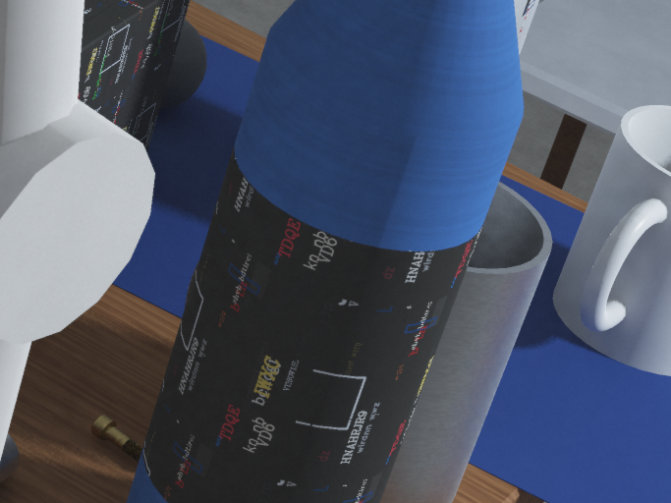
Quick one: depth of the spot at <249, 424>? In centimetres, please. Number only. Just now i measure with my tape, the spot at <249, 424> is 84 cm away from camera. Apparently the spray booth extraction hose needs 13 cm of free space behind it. 84
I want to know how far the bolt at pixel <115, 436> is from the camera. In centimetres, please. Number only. 97.7
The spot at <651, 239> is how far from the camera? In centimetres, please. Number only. 114
